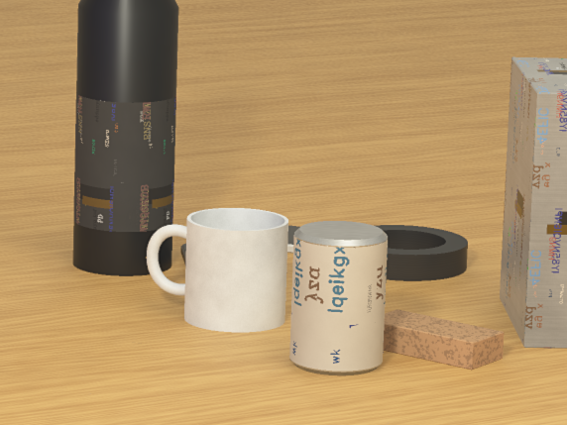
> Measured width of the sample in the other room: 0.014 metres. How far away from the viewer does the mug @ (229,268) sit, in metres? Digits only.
2.67
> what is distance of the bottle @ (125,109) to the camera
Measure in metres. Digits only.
2.82
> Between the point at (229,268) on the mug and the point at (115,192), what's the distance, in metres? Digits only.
0.21
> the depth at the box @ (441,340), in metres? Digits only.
2.61
